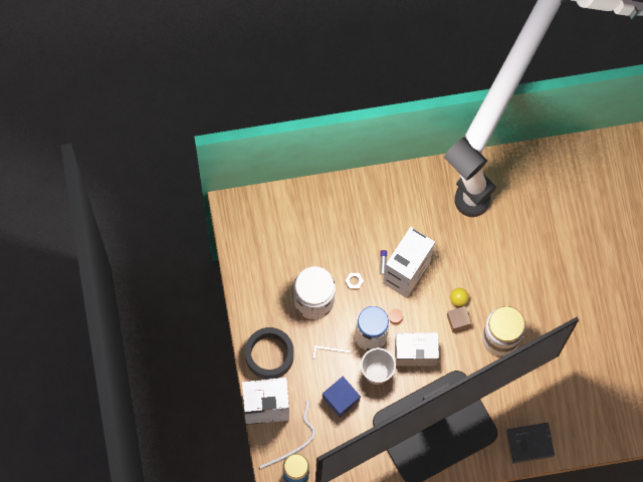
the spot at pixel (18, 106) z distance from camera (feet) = 18.3
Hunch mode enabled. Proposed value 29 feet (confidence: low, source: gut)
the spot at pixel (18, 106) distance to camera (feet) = 18.3
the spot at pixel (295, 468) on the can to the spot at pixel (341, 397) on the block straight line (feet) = 0.7
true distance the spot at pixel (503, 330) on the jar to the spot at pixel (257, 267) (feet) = 1.8
